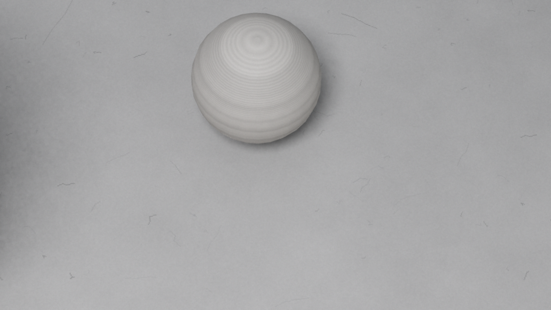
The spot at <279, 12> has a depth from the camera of 44.8 centimetres.
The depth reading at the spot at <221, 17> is 44.7 centimetres.
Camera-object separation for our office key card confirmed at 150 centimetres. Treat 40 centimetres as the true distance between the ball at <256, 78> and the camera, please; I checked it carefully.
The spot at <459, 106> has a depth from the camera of 44.5 centimetres.
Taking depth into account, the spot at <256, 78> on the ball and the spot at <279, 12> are 7 centimetres apart.
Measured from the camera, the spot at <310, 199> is 42.4 centimetres away.
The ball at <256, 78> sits 40 centimetres from the camera.
